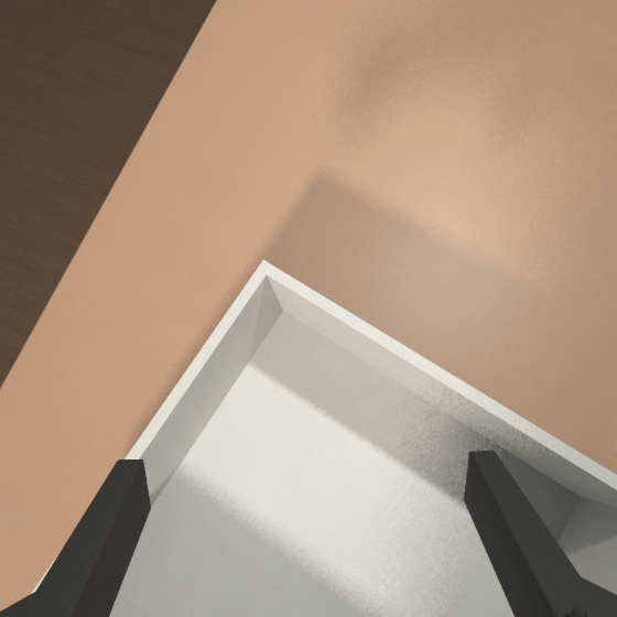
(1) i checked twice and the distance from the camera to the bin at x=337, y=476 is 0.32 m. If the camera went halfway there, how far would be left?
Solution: 0.16 m
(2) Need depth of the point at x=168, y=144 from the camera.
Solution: Approximately 0.391 m
